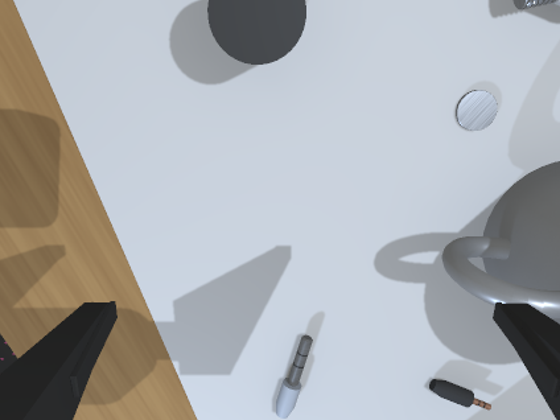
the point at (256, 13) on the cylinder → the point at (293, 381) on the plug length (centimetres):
18.8
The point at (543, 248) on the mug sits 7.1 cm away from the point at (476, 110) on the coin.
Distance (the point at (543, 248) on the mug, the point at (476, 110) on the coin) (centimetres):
7.1
